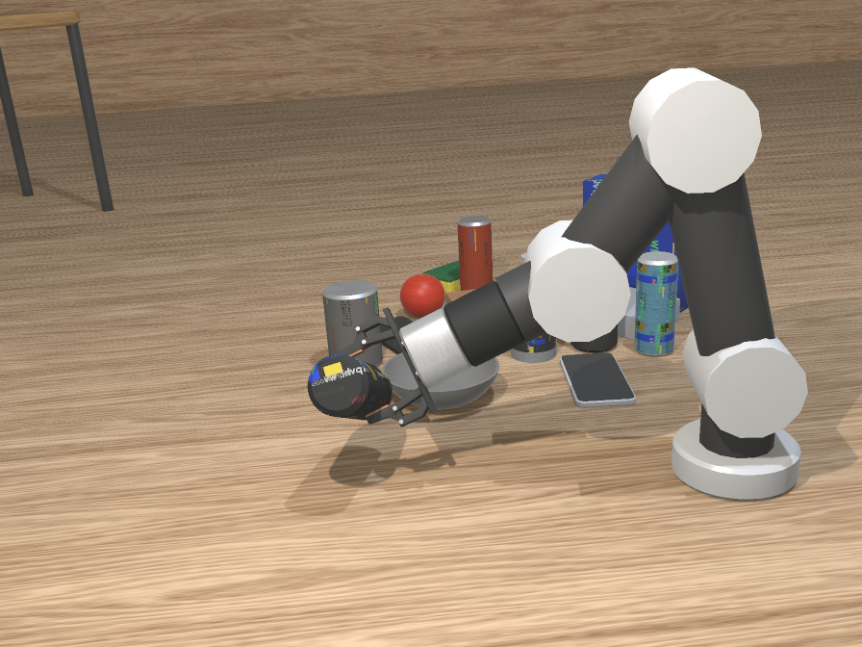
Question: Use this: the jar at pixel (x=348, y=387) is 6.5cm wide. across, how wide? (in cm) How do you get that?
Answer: Real size ≈ 6.5 cm (from the question)
Answer: 6.5 cm
